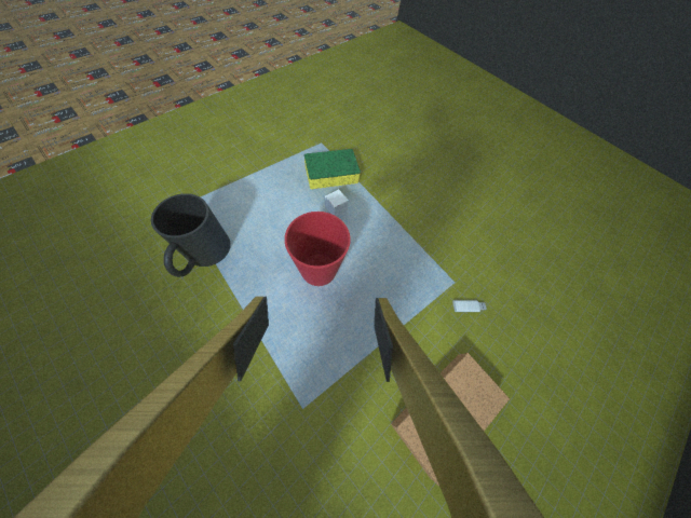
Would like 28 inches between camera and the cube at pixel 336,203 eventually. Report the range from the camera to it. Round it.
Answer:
18 inches
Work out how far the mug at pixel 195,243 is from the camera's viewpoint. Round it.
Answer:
14 inches
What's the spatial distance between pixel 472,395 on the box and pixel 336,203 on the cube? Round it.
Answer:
14 inches
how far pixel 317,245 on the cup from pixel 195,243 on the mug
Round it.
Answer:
7 inches
